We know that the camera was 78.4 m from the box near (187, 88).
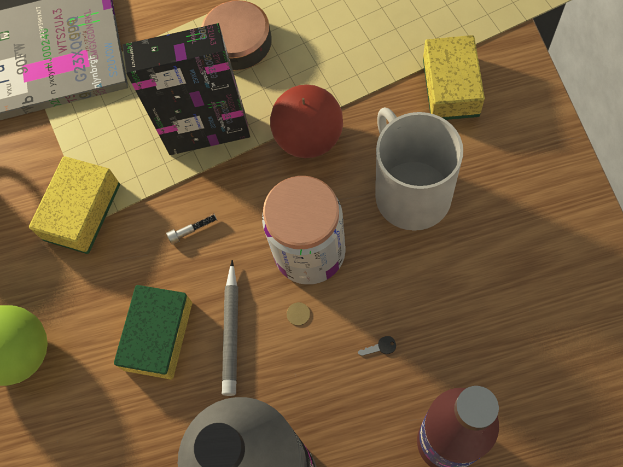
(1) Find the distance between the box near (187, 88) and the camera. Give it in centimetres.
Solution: About 78.4 centimetres, going by the photo. Is 78.4 m a typo?
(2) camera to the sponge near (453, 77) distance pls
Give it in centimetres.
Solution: 86.7 centimetres
